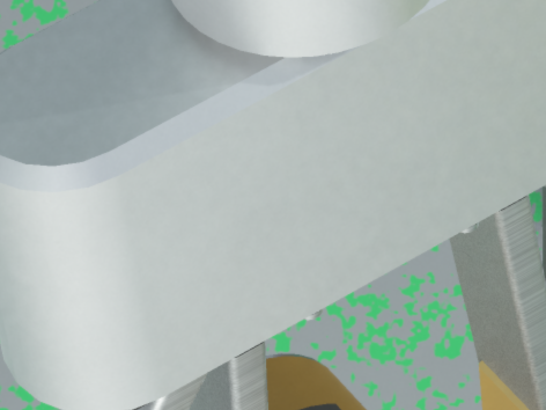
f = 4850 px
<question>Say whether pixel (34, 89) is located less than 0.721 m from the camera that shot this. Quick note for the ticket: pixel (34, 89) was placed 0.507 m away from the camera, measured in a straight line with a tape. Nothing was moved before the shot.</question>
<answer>yes</answer>
